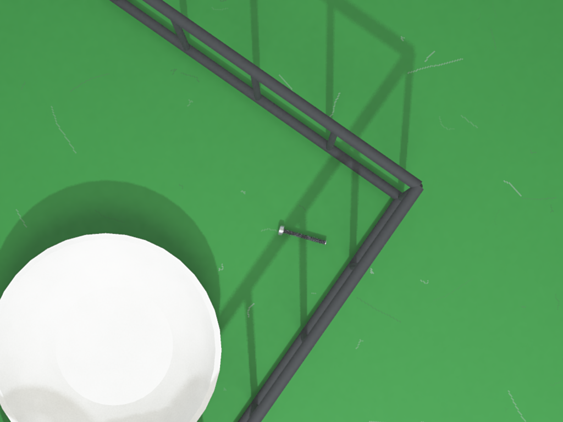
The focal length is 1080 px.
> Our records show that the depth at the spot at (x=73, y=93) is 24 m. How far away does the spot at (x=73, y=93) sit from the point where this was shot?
It looks closer to 24 inches, so I'd double-check that 24 m.
